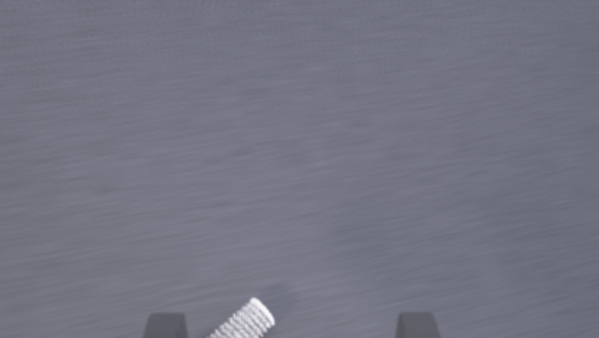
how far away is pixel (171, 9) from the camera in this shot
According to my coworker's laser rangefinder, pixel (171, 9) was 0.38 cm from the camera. I think there's been a mix-up: it looks like 32.7 cm, not 0.38 cm.
